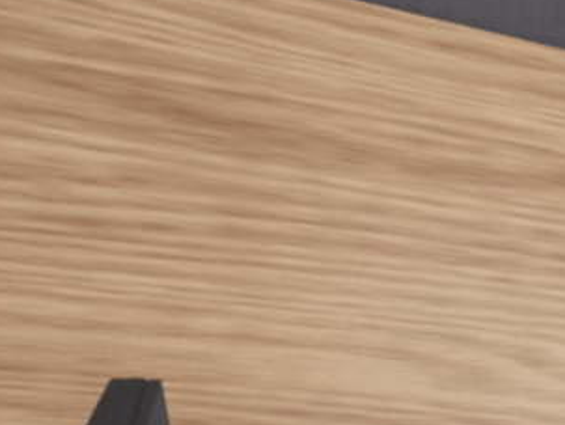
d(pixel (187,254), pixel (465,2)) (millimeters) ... 109
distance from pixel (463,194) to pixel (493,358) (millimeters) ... 60
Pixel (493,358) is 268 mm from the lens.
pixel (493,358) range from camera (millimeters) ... 268
